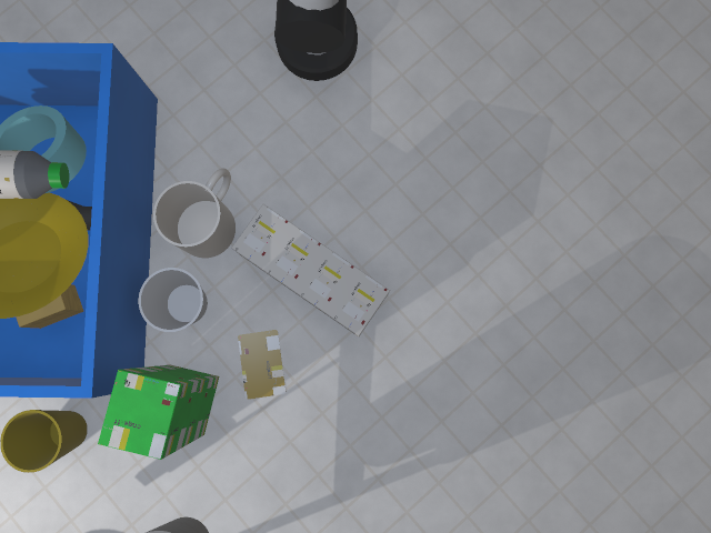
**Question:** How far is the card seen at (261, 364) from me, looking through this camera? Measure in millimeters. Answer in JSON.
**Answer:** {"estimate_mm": 877}

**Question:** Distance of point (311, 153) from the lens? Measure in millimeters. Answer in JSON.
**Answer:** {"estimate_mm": 913}

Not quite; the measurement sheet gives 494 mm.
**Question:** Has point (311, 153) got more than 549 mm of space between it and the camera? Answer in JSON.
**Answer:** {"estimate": false}

